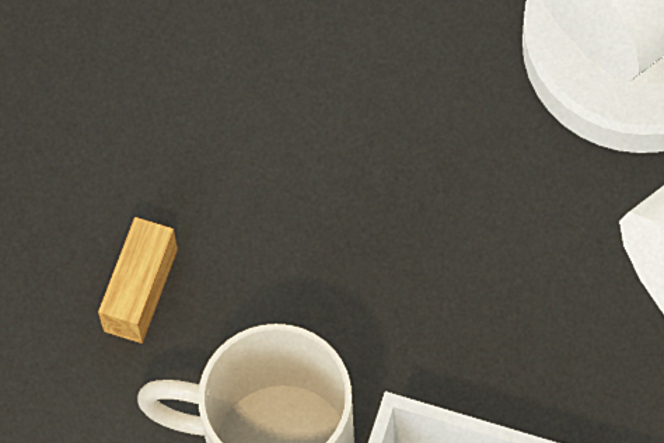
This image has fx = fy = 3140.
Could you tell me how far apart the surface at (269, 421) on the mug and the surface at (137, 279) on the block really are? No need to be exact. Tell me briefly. Estimated: 0.1 meters.
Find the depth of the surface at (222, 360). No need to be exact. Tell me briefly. Roughly 1.7 meters from the viewpoint.
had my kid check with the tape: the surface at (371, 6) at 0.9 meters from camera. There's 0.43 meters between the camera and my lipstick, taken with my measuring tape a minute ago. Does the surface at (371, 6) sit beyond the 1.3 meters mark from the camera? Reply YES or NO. NO.
